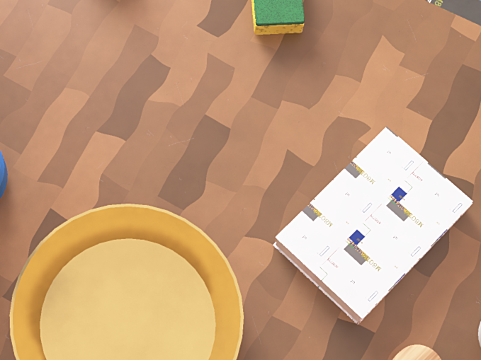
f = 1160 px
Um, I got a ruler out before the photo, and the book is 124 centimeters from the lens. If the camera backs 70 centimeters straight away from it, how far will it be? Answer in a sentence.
Going by the figure you gave, it's 194 centimeters.

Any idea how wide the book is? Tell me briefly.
12 centimeters

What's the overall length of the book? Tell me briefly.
18 centimeters end to end.

